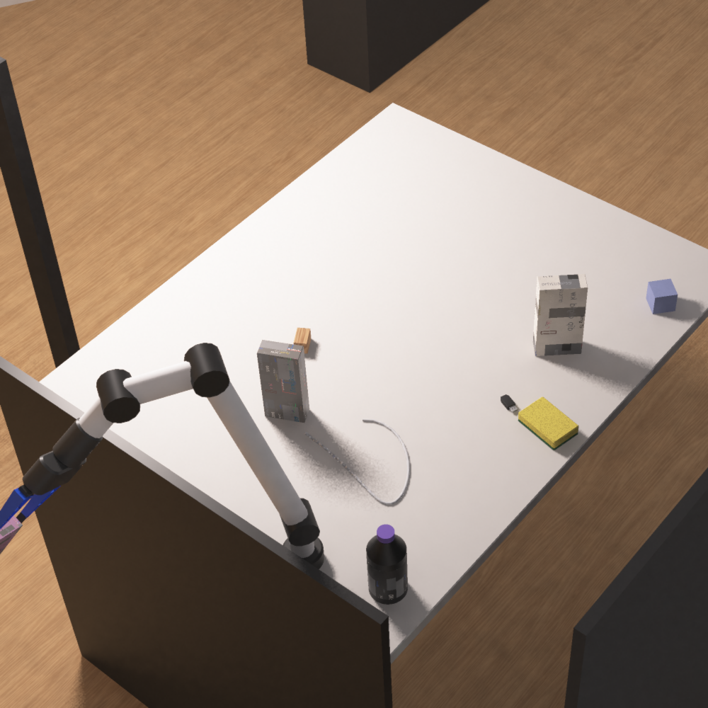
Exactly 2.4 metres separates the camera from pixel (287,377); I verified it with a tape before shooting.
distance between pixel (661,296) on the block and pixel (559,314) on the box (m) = 0.2
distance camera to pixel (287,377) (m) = 2.4
